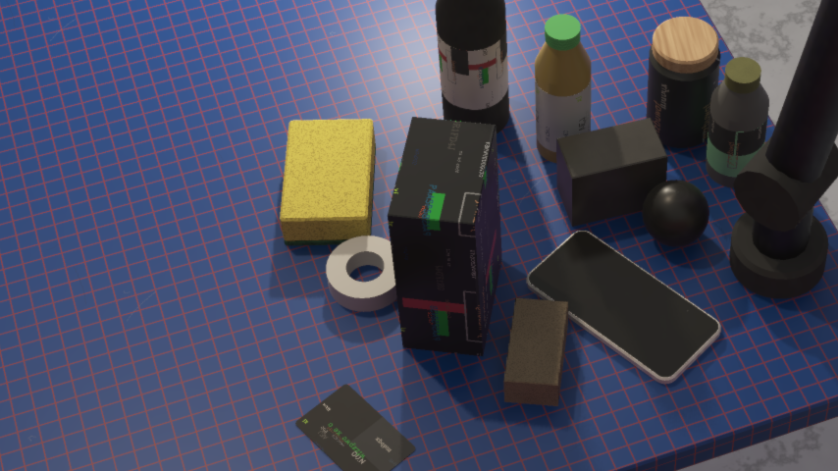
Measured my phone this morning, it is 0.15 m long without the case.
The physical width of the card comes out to 0.05 m.
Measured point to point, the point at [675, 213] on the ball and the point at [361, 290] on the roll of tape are 0.27 m apart.
